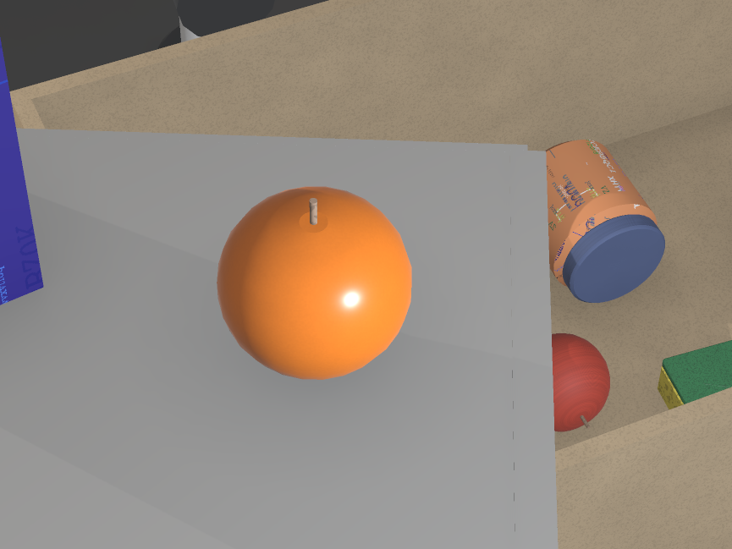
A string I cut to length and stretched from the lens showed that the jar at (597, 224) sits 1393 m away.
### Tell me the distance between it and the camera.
It looks closer to 1393 millimeters, so I'd double-check that 1393 m.

